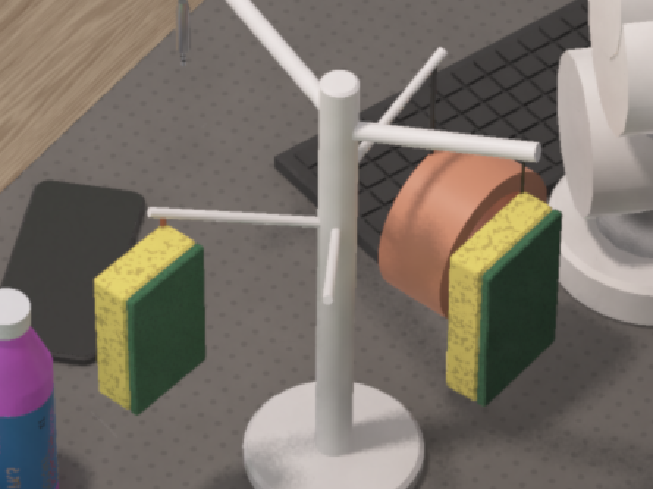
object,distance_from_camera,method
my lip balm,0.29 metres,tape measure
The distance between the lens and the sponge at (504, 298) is 2.56 metres.
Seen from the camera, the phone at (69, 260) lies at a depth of 2.91 metres.
